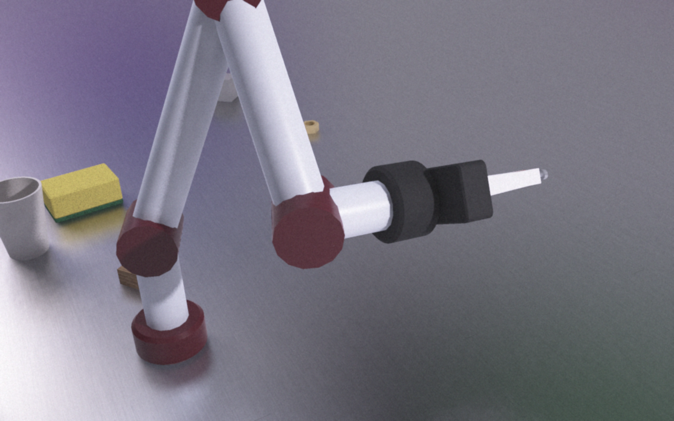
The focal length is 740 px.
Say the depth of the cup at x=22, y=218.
Depth: 89.2 cm.
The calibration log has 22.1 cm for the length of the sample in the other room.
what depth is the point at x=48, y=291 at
I'd estimate 86.5 cm.
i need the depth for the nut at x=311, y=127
Somewhere near 122.6 cm.
